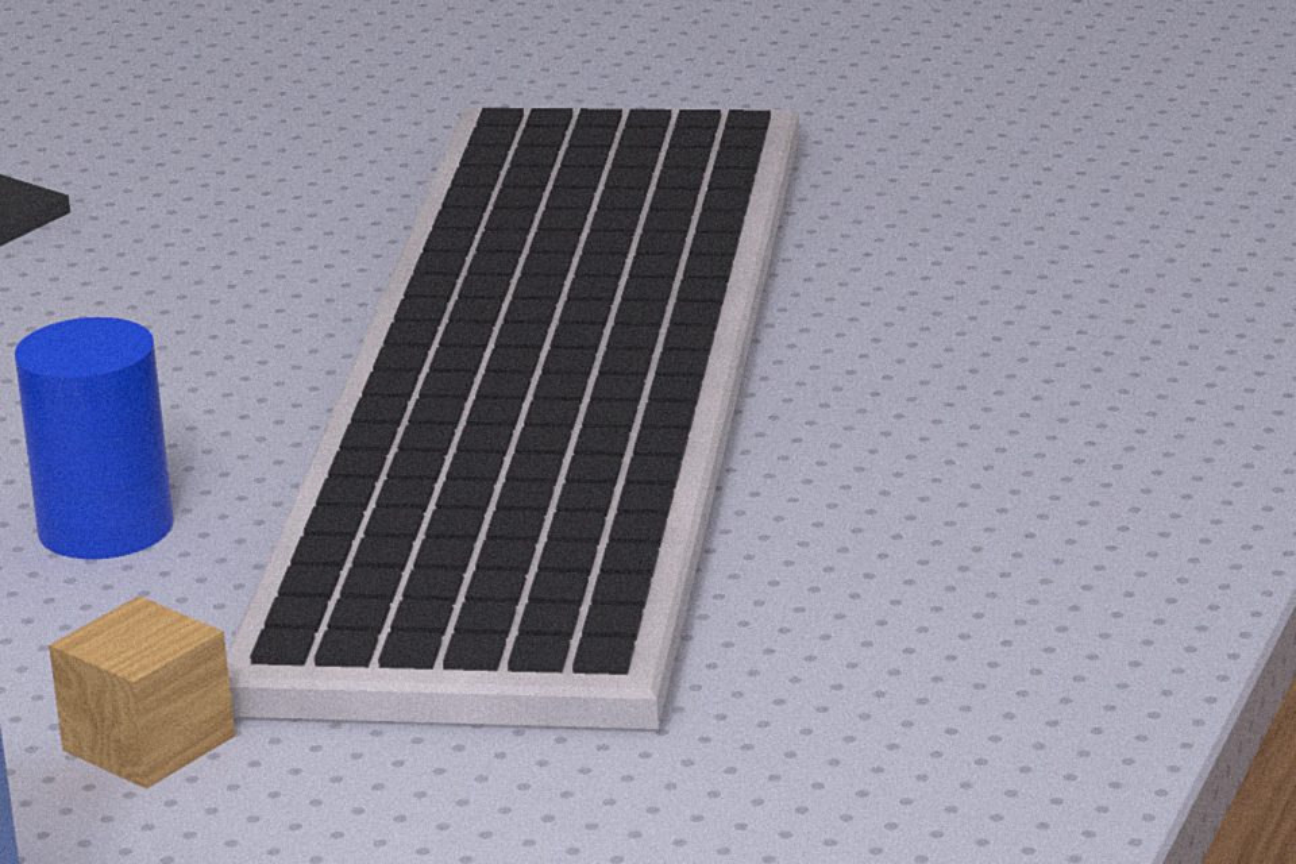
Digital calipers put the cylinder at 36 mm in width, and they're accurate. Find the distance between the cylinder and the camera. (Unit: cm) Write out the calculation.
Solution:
Actual size ≈ 3.6 cm (as stated)
Opposite edges: (27, 446), (162, 429)
Size in pixels = √((162 − 27)² + (446 − 429)²) = 136 px
Focal length ≈ 3980 px
Depth = focal length × actual size / size in pixels = 3980 × 3.6 / 136 = 105.4 cm
